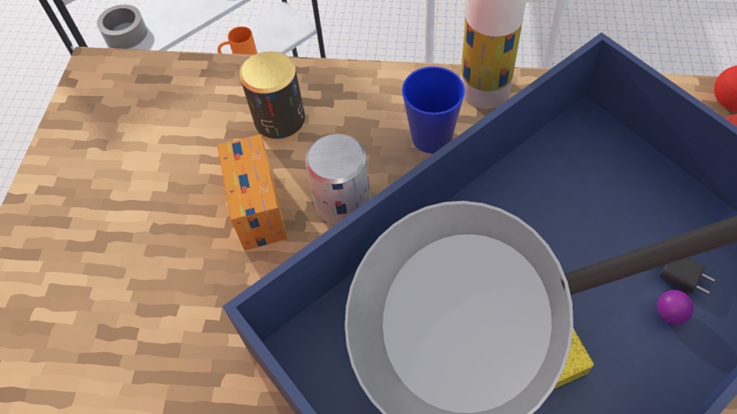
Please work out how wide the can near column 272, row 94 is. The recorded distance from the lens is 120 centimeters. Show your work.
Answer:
Depth ≈ 120.0 cm (your figure)
Edge pixels: (248, 101), (299, 88)
Apparent span = √((299 − 248)² + (101 − 88)²) = 53 px
Focal length ≈ 700 px
True span = depth × apparent span / focal length = 120.0 × 53 / 700 = 9.1 cm
